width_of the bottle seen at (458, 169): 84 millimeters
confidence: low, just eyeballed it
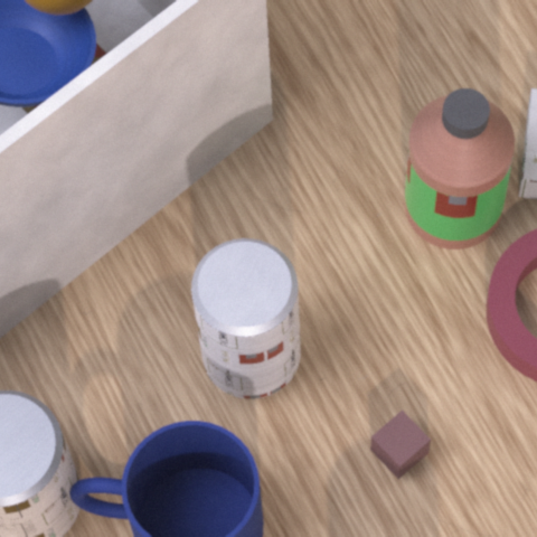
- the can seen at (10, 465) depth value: 1197 millimeters
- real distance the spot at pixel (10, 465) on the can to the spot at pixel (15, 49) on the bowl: 295 millimeters
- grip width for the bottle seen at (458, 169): 67 millimeters
